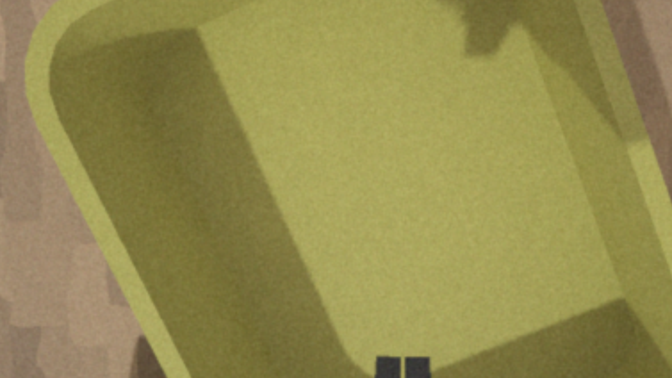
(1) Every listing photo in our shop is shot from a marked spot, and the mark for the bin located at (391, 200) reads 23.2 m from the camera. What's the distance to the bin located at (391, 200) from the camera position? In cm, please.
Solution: It looks closer to 23.2 cm, so I'd double-check that 23.2 m.
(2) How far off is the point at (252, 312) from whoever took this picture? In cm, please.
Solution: 24.5 cm.
